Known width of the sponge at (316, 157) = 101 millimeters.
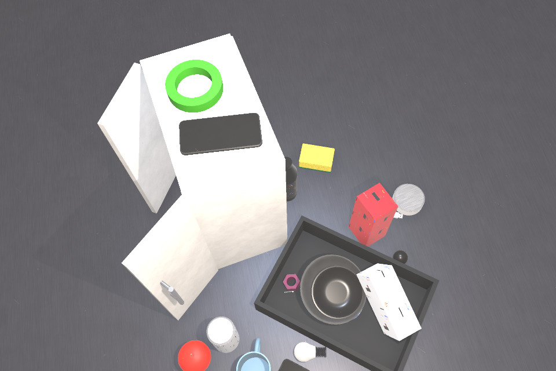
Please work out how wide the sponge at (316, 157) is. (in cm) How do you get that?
Real size ~ 10.1 cm (given)
No estimate is needed, so the answer is 10.1 cm.
